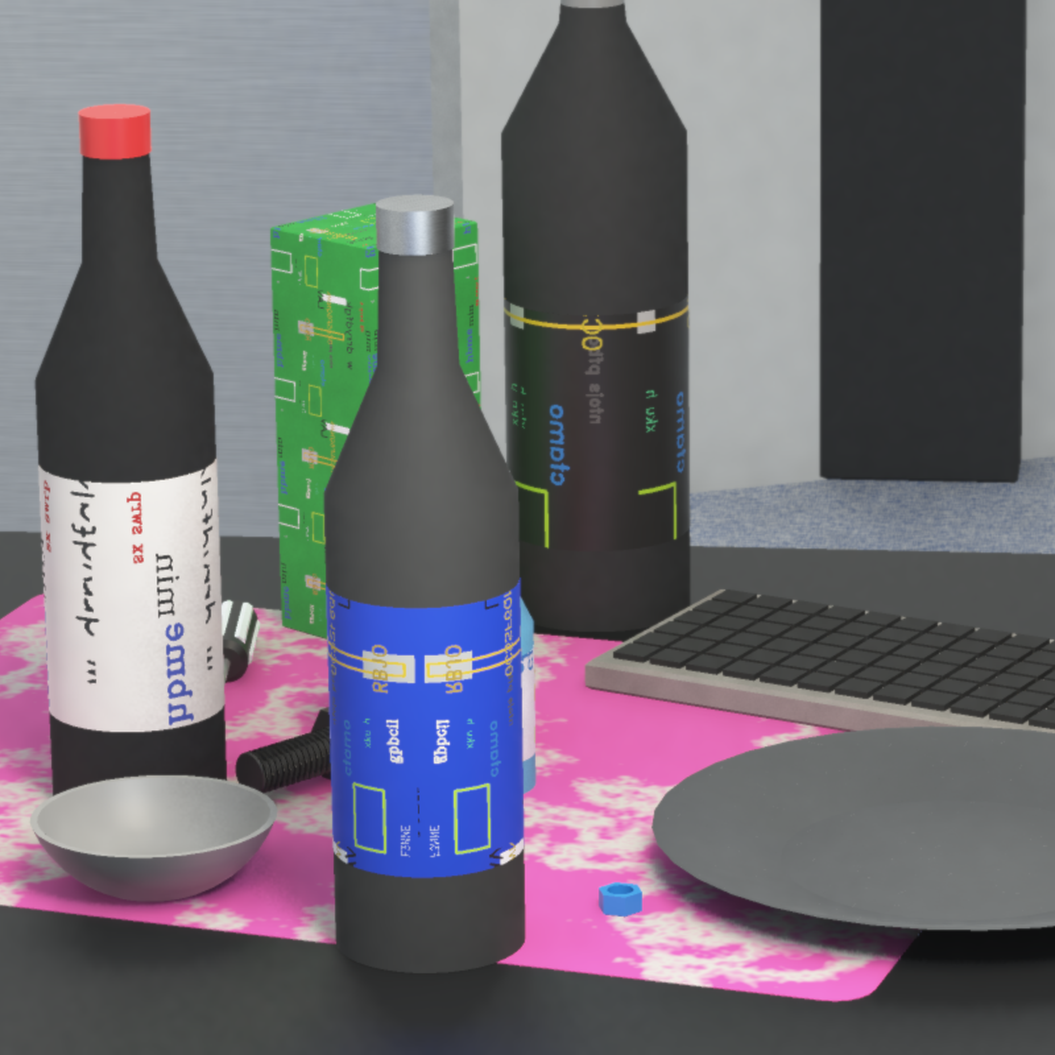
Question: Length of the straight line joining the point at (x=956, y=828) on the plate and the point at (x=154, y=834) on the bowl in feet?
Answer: approx. 1.1 feet

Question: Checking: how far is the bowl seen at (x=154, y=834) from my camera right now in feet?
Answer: approx. 7.1 feet

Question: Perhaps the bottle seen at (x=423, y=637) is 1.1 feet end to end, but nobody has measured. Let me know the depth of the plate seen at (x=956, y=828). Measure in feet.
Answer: approx. 7.1 feet

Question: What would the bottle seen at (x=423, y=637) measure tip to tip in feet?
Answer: approx. 1 foot

